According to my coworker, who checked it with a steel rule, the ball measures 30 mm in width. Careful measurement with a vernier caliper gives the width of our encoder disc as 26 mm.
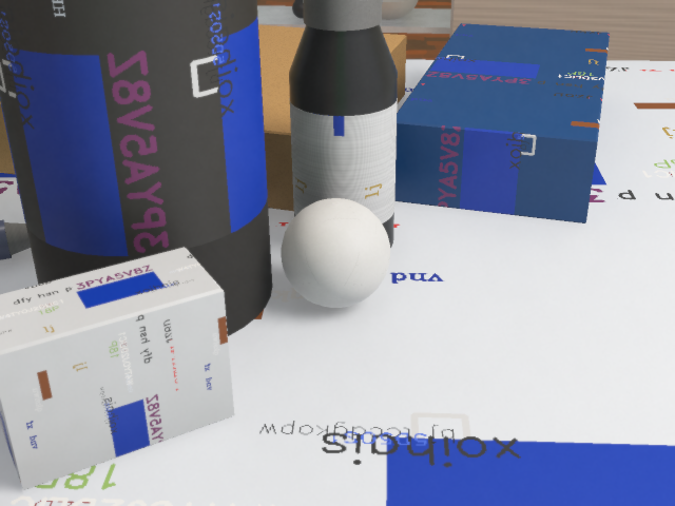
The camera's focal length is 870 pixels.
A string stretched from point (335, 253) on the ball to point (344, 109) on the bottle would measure 45 mm.
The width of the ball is 30 mm.
